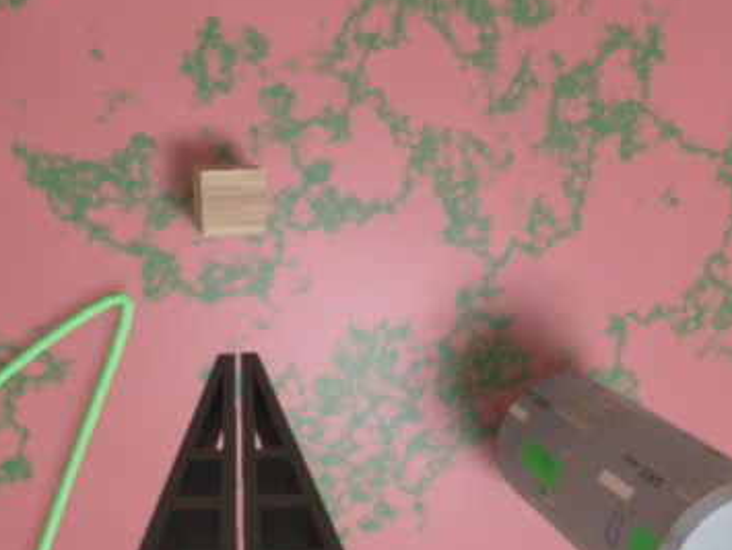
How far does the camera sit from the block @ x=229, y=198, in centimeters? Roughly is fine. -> 25
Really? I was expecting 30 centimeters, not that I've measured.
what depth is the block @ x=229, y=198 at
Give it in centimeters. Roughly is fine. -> 25
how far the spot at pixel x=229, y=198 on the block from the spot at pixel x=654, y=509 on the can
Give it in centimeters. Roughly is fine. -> 20
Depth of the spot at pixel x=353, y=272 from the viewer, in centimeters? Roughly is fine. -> 31
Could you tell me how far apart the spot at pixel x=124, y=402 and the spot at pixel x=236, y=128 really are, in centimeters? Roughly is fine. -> 13
